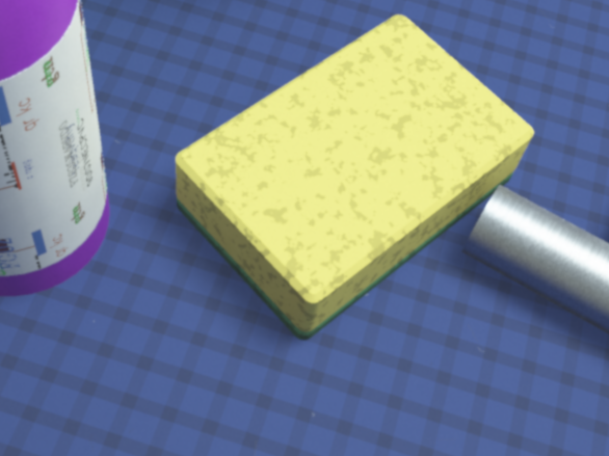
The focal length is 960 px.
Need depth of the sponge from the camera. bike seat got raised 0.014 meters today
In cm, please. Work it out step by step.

Real size ≈ 7.3 cm
Endpoints: (288, 84), (420, 251)
Size in pixels = √((420 − 288)² + (251 − 84)²) = 213 px
Distance from the camera = focal length × real size / size in pixels = 960 × 7.3 / 213 = 32.9 cm
